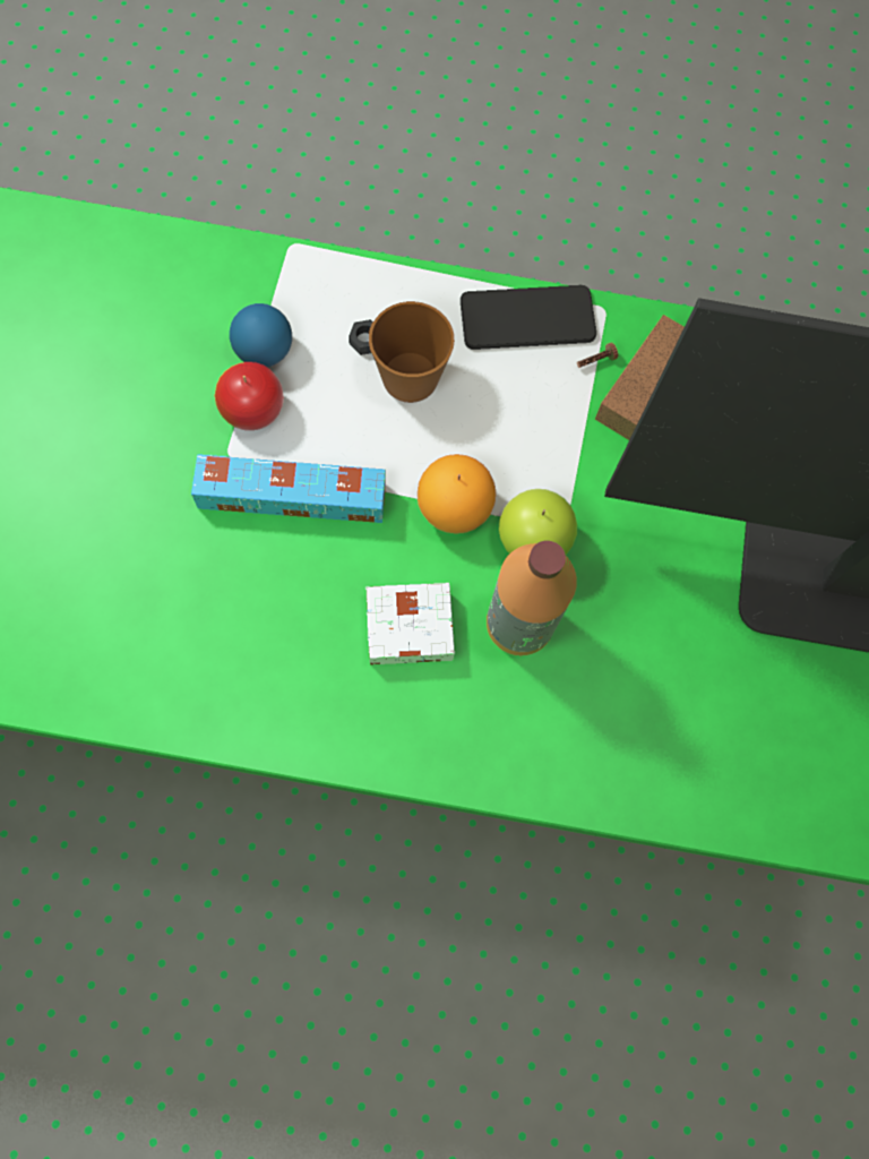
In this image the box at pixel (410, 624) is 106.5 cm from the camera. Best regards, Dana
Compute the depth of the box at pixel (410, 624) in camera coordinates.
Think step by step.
Distance ≈ 106.5 cm (from the question)
Answer: 106.5 cm
